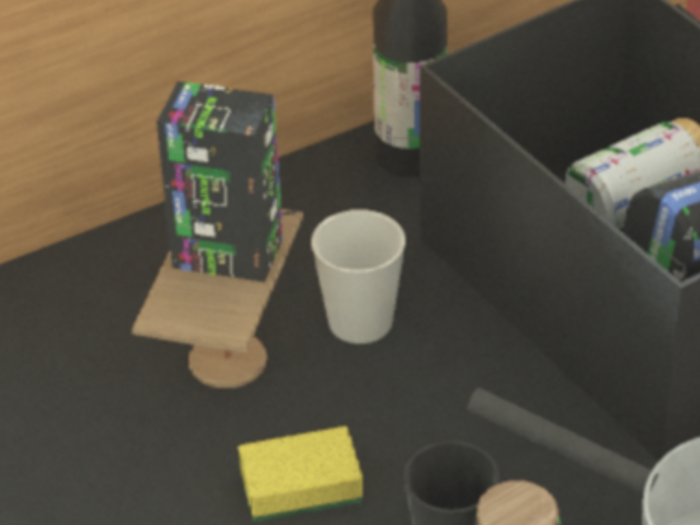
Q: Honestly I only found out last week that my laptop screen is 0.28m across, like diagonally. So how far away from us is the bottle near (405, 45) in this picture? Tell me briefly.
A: Roughly 2.13m.
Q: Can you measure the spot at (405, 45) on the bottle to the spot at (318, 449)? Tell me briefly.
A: Somewhere around 0.45m.
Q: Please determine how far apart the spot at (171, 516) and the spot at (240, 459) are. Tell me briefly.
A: Looks like 0.08m.
